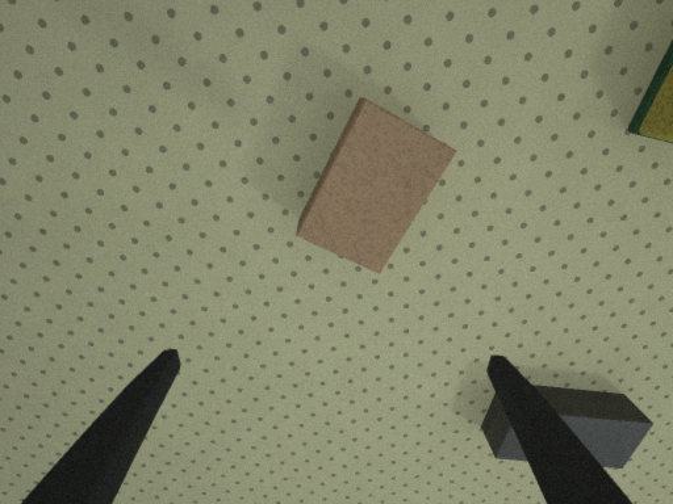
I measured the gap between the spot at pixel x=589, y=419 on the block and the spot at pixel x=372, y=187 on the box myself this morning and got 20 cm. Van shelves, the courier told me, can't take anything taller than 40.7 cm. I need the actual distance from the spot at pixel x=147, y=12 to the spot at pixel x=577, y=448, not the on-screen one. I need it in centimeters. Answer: Straight line: 21.3 cm.
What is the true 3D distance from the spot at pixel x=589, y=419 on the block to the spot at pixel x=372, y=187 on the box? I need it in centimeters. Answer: You said it's 20 cm.
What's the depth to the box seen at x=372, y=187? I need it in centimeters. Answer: 15.8 cm.
